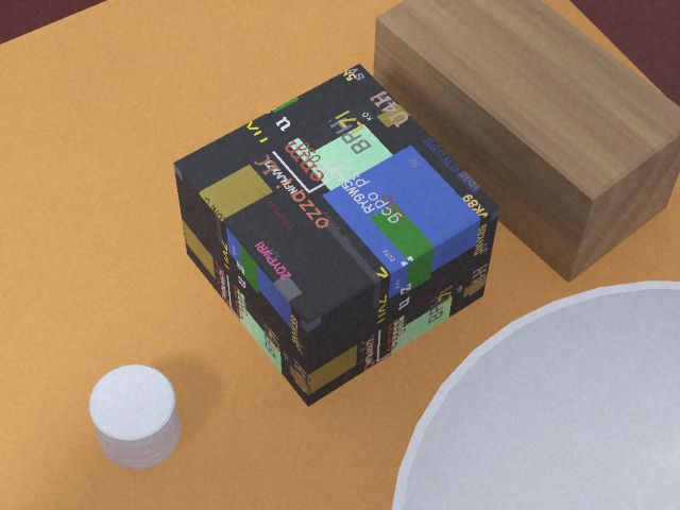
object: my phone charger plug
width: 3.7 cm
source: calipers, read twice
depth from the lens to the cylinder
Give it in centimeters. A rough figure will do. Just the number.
41

